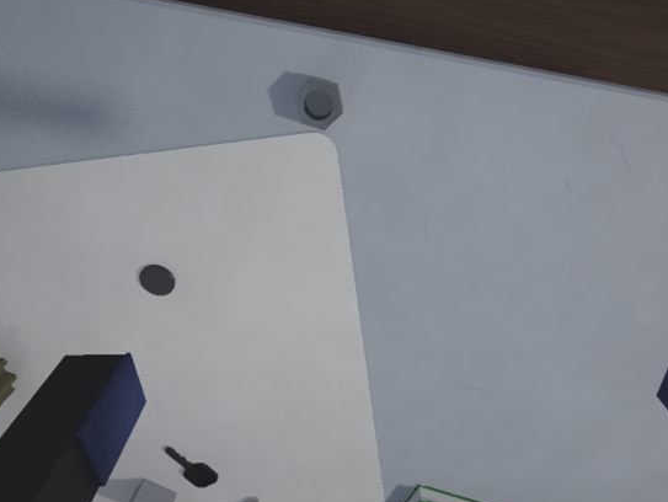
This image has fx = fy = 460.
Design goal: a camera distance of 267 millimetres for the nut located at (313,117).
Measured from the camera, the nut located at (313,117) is 206 millimetres away.
